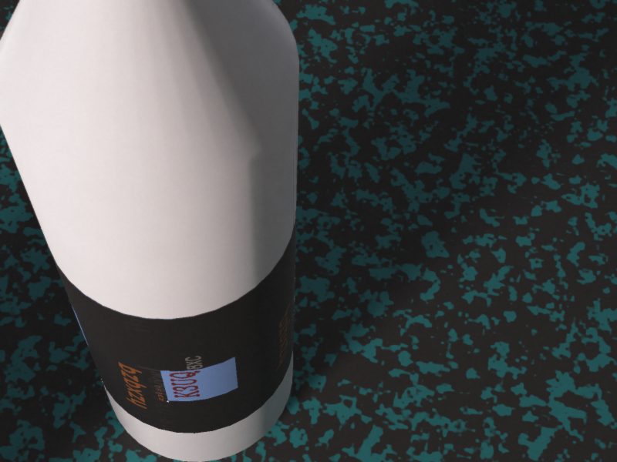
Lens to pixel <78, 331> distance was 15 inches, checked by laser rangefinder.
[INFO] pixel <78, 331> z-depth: 15 inches
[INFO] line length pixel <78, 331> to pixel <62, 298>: 0.6 inches
